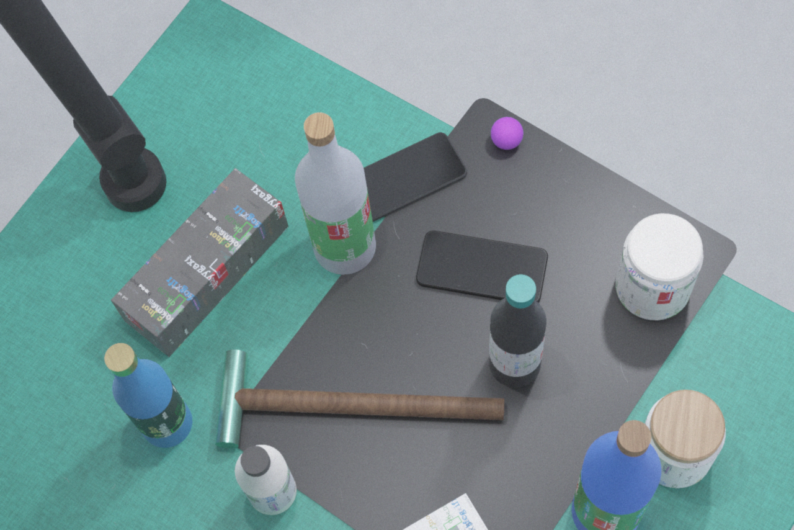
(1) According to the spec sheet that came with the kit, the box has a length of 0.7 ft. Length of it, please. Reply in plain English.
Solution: The overall length of the box works out to 0.7 ft.
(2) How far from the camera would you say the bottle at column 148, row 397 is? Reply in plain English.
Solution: Along the camera's viewing axis, the bottle at column 148, row 397 is 4.6 ft out.
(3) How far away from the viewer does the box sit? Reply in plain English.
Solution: The z-distance from the camera to the box is 5 ft.
